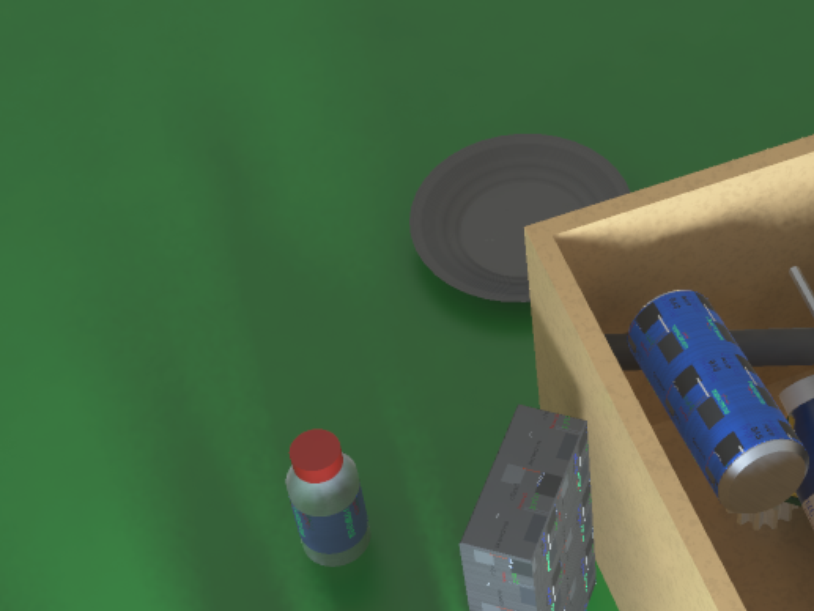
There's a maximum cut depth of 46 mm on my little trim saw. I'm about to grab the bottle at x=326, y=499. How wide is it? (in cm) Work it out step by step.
Depth ≈ 116.2 cm
Edge pixels: (291, 506), (361, 488)
Apparent span = sqrt((361 - 291)^2 + (506 - 488)^2) = 72 px
Focal length ≈ 1950 px
Physical span = depth * apparent span / focal length = 116.2 * 72 / 1950 = 4.3 cm
